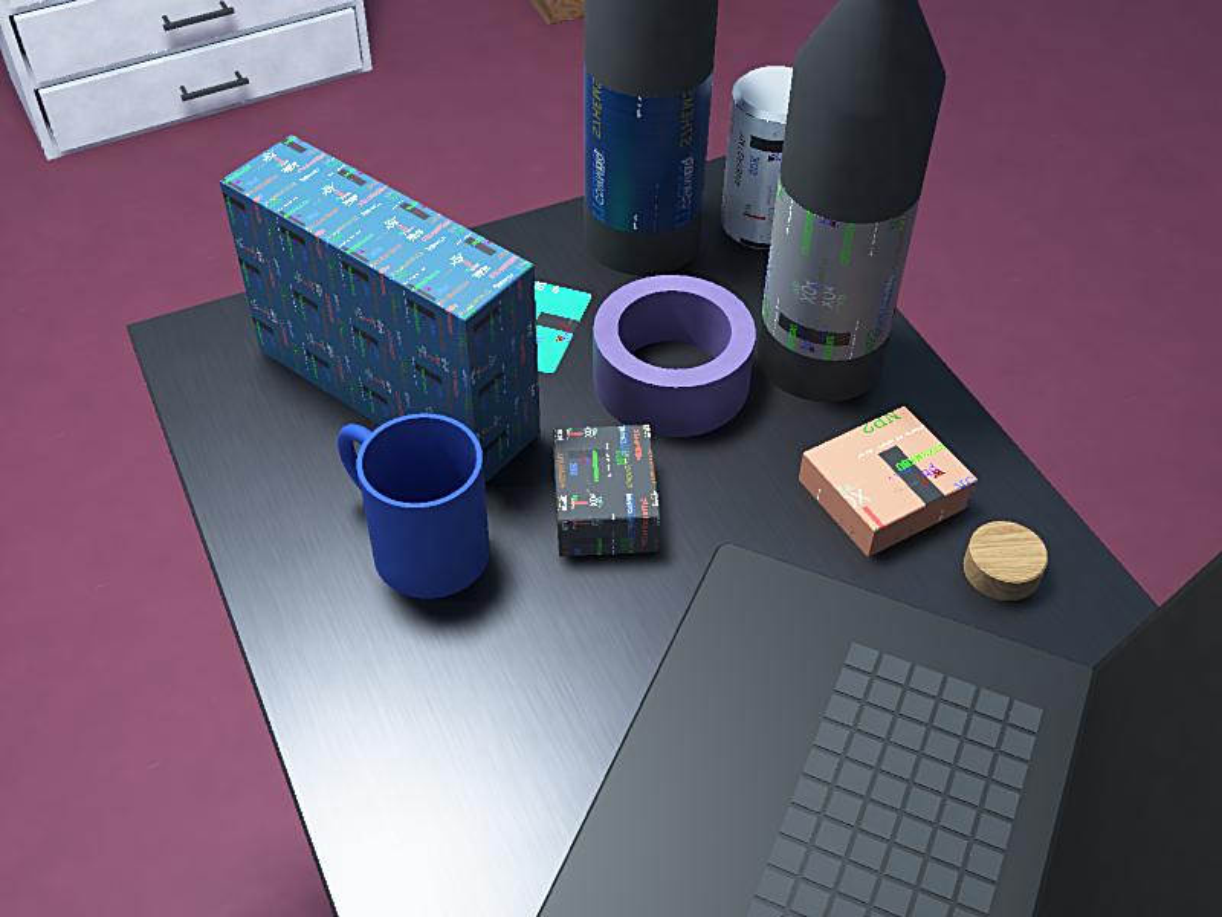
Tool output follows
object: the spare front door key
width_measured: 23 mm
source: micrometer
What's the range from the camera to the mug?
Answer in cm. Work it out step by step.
Physical size ≈ 6.9 cm
Edges: (365, 516), (484, 495)
Size in pixels = √((484 - 365)² + (516 - 495)²) = 121 px
Focal length ≈ 1420 px
Distance from the camera = focal length · physical size / size in pixels = 1420 · 6.9 / 121 = 81.0 cm
